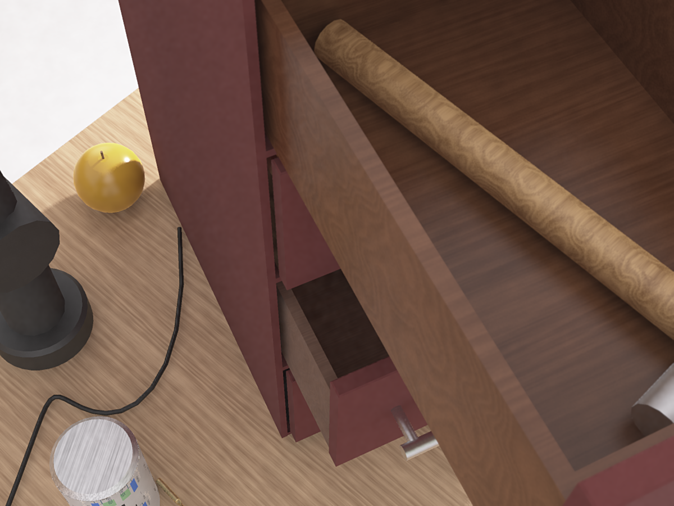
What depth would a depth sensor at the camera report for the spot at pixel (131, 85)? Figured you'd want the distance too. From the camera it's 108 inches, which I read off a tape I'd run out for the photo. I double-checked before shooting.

108 inches from the camera.

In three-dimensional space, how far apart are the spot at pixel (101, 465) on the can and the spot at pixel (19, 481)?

7 inches

